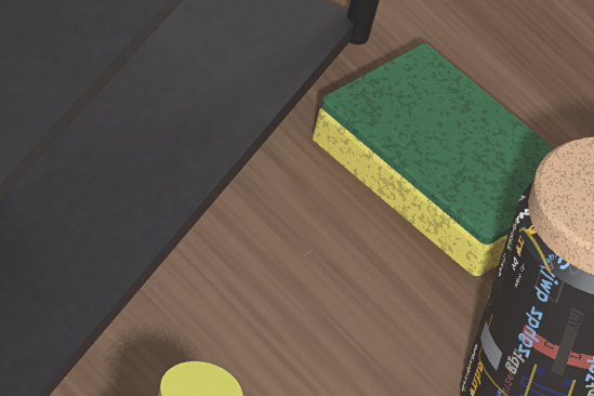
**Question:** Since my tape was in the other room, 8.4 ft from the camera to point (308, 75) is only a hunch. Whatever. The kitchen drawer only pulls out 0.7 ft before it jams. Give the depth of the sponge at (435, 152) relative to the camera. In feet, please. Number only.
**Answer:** 6.3

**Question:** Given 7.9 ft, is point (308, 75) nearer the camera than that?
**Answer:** Yes.

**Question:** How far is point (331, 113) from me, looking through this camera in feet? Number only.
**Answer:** 6.3

